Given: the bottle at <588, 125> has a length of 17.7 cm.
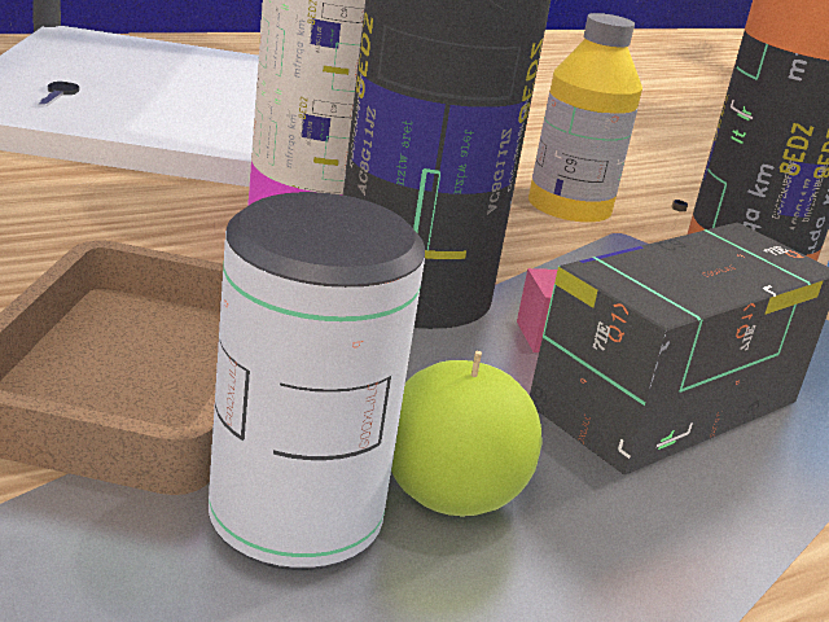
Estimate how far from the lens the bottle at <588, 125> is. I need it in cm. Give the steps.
Physical span ~ 17.7 cm (as stated)
Endpoints: (568, 220), (611, 16)
Span in the image = sqrt((611 - 568)**2 + (220 - 16)**2) = 208 px
Focal length ~ 1090 px
Distance from the camera = focal length * physical span / span in the image = 1090 * 17.7 / 208 = 92.8 cm
